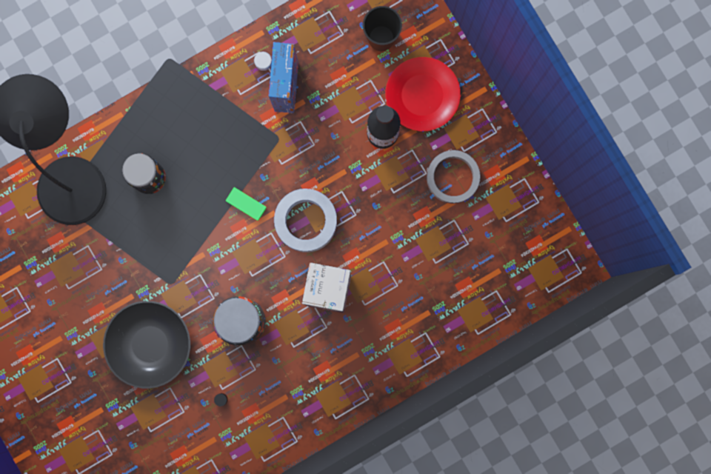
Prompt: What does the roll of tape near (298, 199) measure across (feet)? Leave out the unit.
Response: 0.4

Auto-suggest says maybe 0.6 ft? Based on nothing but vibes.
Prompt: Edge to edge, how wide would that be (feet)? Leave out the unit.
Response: 0.4

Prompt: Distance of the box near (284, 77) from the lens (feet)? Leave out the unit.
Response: 8

